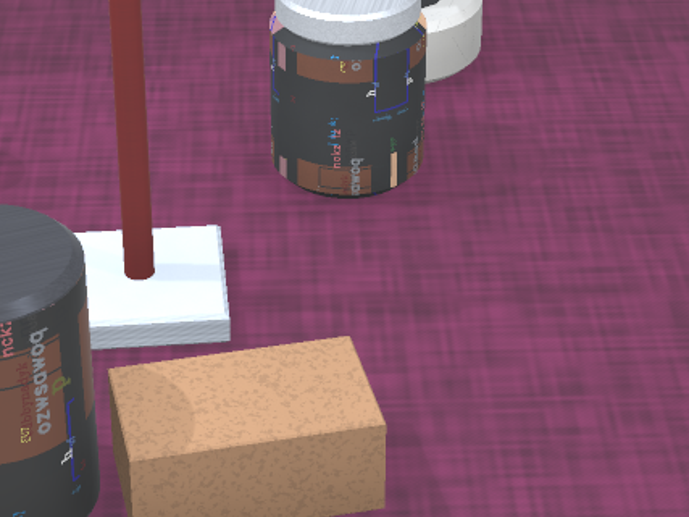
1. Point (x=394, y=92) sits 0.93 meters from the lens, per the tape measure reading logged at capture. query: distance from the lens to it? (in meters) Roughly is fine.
0.93 meters
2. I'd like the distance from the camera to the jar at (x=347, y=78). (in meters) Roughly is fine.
0.92 meters
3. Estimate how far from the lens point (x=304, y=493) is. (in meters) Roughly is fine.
0.77 meters
